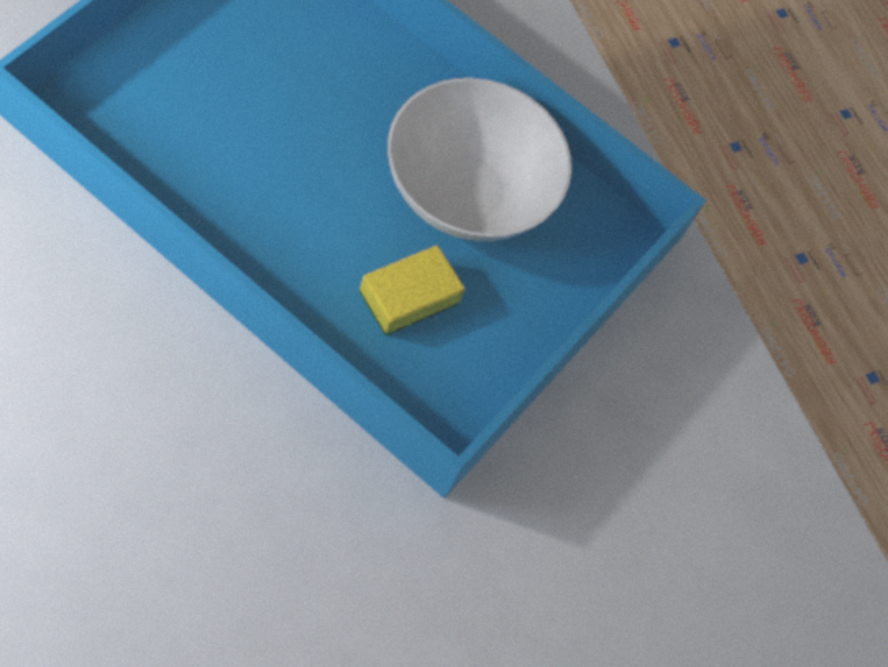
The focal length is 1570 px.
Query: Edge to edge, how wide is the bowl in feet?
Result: 0.6
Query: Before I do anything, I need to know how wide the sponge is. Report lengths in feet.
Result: 0.2
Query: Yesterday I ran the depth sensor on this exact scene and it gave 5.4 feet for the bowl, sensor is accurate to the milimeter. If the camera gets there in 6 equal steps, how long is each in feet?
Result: 0.9
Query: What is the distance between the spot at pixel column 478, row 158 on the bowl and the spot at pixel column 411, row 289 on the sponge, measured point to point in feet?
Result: 0.6
